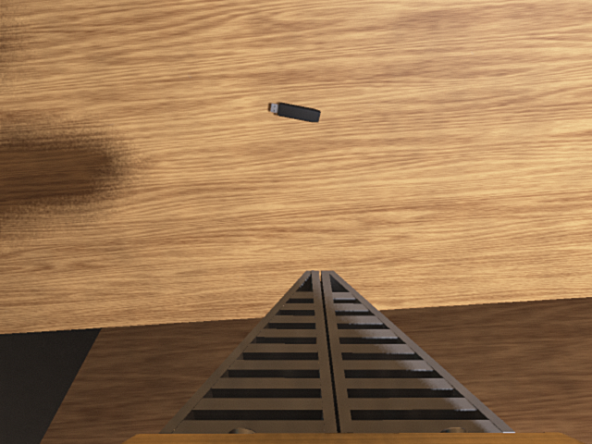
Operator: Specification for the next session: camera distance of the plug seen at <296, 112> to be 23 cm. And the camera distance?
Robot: 30.5 cm
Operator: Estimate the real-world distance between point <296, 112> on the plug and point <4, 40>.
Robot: 24.4 cm
